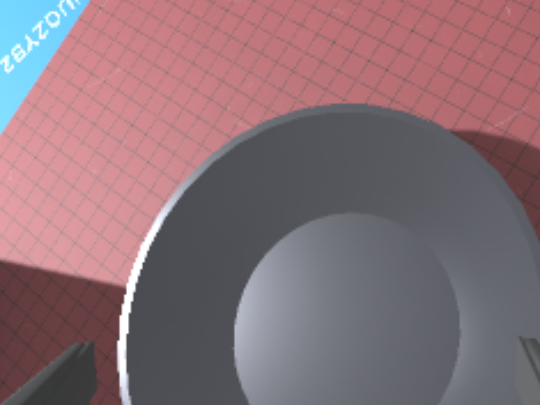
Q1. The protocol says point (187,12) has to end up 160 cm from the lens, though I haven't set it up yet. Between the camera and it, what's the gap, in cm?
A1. 32.8

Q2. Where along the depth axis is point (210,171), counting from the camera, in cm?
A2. 27.3

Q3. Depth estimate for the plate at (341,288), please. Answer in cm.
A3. 26.2

